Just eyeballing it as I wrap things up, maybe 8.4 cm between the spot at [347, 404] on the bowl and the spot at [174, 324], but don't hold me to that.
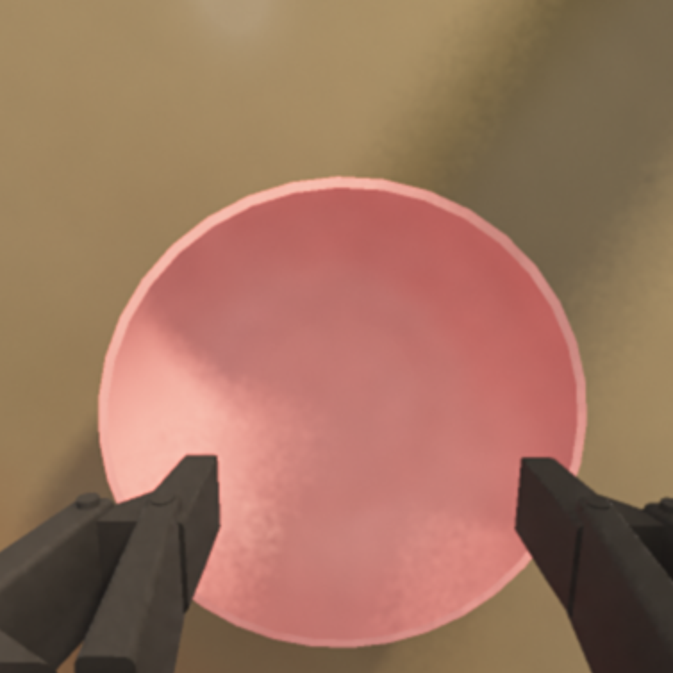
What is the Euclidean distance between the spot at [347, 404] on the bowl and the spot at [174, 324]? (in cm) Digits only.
7.7
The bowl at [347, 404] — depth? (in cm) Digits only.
23.6
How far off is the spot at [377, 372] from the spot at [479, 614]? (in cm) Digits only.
12.6
